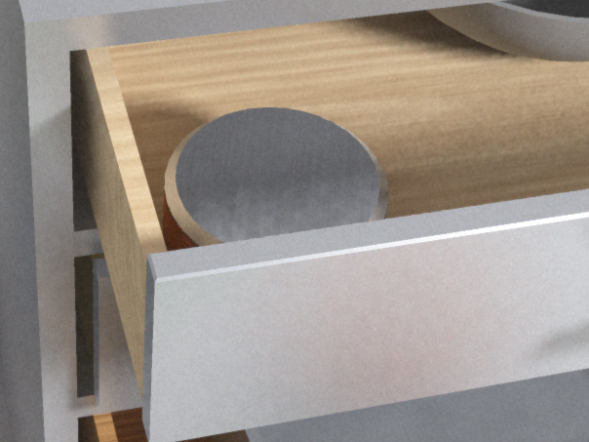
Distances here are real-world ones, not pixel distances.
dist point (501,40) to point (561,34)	3 centimeters.
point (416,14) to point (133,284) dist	23 centimeters.
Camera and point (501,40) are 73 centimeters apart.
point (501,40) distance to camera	73 centimeters.
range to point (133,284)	62 centimeters.
